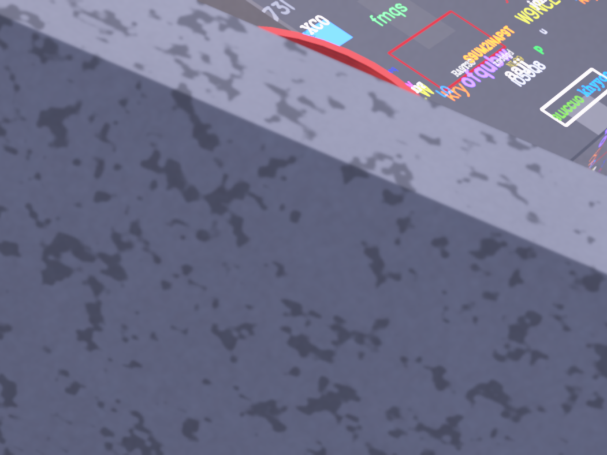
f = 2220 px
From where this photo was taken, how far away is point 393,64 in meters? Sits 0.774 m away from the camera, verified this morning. 0.774 m
